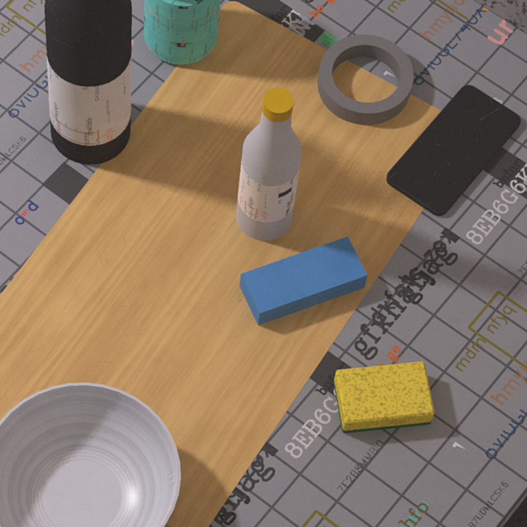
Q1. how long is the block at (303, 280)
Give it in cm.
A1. 13

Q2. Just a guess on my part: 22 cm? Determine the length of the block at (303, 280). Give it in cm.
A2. 13

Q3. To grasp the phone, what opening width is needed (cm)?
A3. 8

